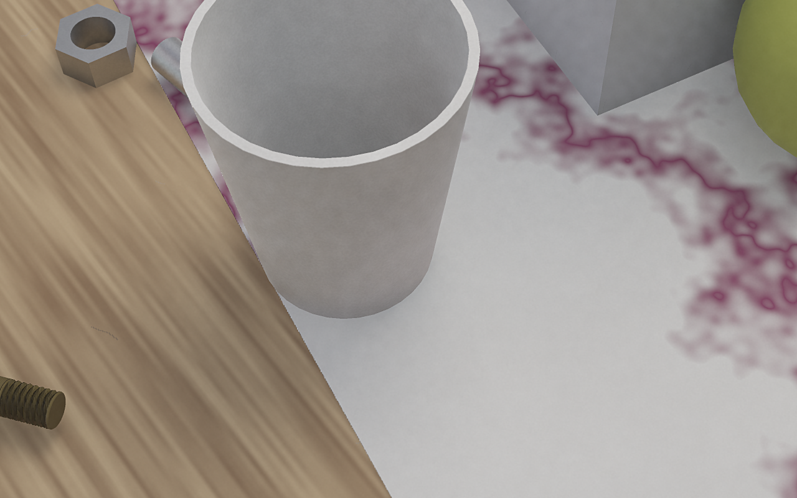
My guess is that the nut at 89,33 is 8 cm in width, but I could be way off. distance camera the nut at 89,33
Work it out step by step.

Actual size: about 2.9 cm
Edge pixels: (59, 61), (133, 30)
Apparent size = sqrt((133 - 59)^2 + (61 - 30)^2) = 80 px
Focal length: about 1310 px
Distance = focal length * actual size / apparent size = 1310 * 2.9 / 80 = 47.5 cm
